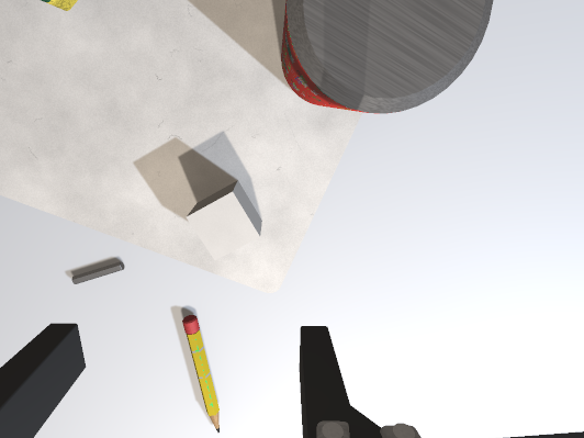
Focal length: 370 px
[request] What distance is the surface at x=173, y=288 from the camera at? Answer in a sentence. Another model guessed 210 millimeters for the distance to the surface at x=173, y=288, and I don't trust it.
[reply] The surface at x=173, y=288 is at a depth of 263 millimeters.
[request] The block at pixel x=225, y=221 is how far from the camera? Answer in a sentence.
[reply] The depth of the block at pixel x=225, y=221 is 216 millimeters.
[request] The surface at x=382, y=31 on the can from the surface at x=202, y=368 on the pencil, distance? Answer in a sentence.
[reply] The distance from the surface at x=382, y=31 on the can to the surface at x=202, y=368 on the pencil is 254 millimeters.
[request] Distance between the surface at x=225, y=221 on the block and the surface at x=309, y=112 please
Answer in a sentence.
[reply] Between the surface at x=225, y=221 on the block and the surface at x=309, y=112, the distance is 84 millimeters.
